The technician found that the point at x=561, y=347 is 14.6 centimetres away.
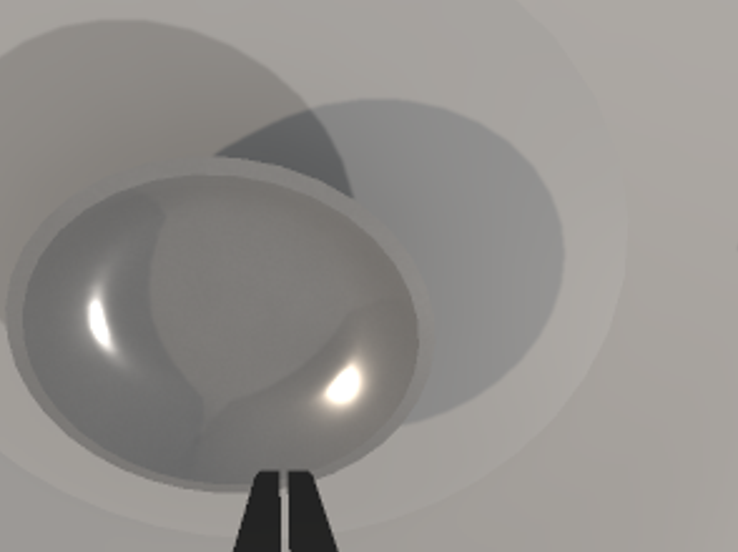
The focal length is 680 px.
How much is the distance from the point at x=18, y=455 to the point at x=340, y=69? 11.5 centimetres.
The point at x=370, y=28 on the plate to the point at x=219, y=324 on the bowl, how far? 6 centimetres.
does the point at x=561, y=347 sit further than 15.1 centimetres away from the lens No.
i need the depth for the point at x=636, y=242 13.3 centimetres.
